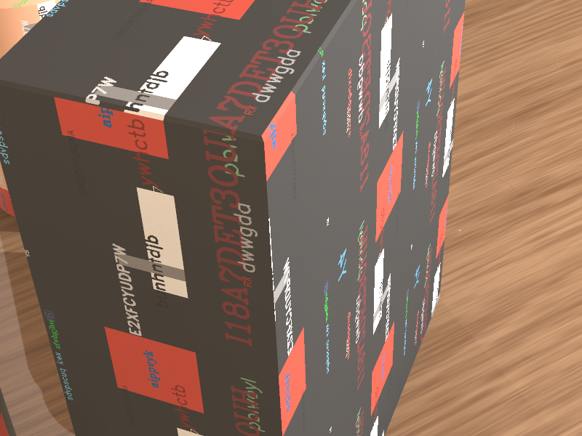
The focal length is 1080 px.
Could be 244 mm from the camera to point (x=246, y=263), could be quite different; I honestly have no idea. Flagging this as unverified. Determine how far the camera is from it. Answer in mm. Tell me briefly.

Relative to the camera, point (x=246, y=263) sits at a depth of 225 mm.

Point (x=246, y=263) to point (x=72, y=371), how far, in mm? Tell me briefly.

Going straight from point (x=246, y=263) to point (x=72, y=371) covers 77 mm.

